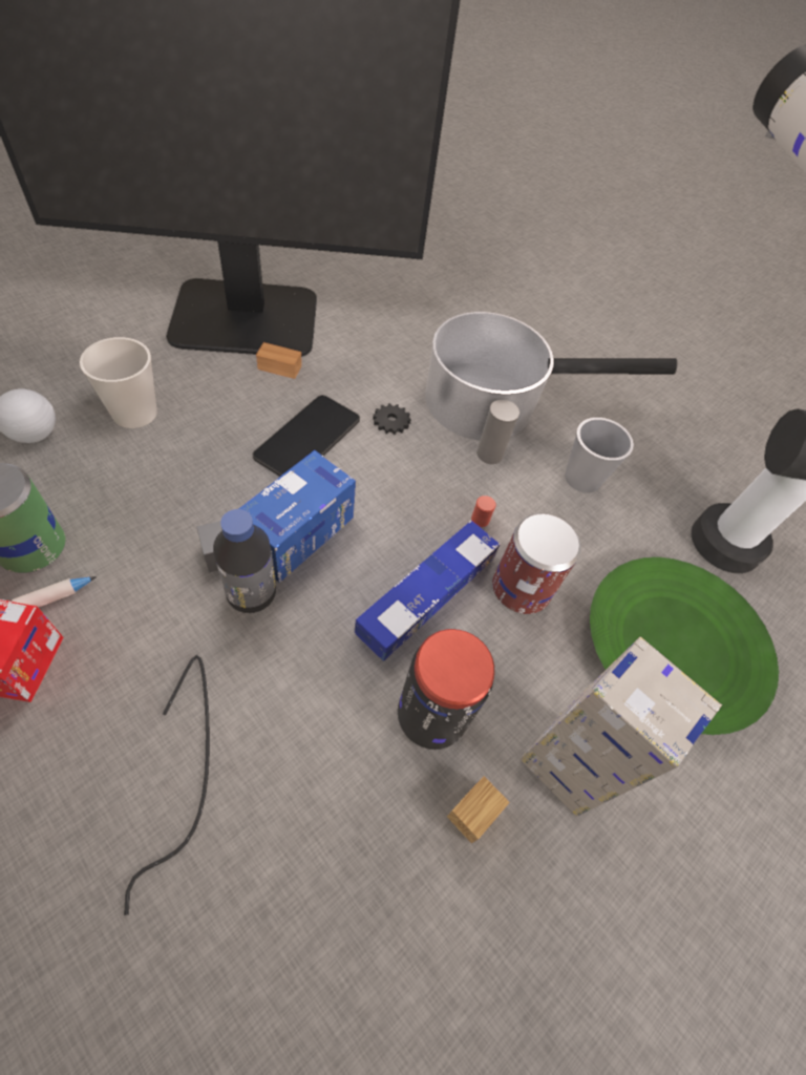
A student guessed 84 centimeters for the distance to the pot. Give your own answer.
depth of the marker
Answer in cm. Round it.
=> 65 centimeters
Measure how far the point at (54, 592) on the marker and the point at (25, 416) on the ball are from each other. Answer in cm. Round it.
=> 24 centimeters
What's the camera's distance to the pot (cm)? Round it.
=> 95 centimeters
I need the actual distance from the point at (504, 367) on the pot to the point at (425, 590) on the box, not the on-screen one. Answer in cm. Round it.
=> 44 centimeters
